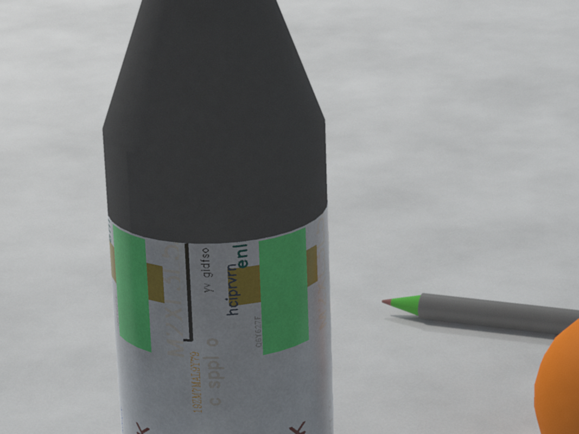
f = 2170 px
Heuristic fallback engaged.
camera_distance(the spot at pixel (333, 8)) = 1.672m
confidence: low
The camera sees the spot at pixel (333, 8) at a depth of 1.238m.
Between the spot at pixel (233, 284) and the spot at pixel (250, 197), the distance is 0.024m.
